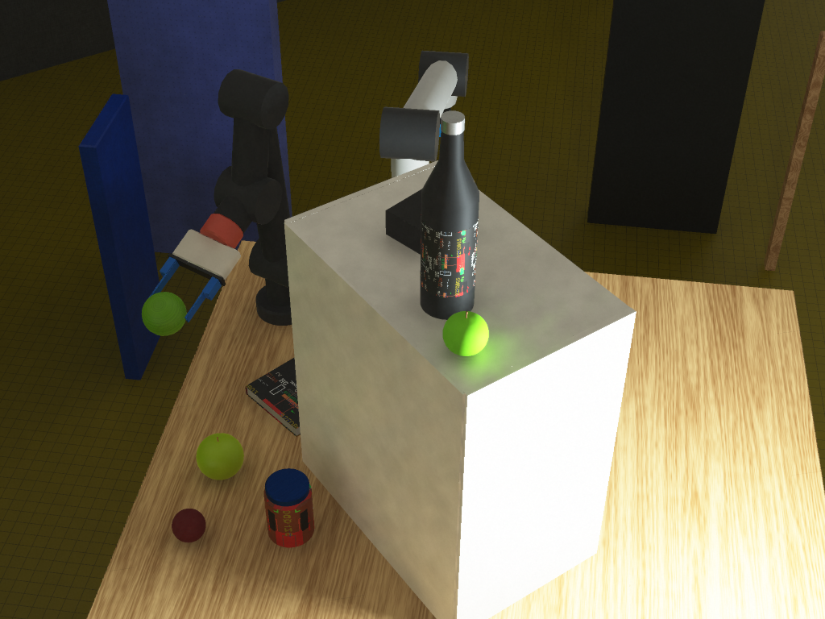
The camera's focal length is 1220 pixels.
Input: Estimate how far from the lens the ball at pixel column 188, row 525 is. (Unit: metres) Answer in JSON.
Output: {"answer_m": 2.02}
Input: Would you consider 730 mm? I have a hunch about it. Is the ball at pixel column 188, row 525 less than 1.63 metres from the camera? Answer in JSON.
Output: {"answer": false}
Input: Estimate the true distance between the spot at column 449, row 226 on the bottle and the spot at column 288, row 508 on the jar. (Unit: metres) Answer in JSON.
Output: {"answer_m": 0.64}
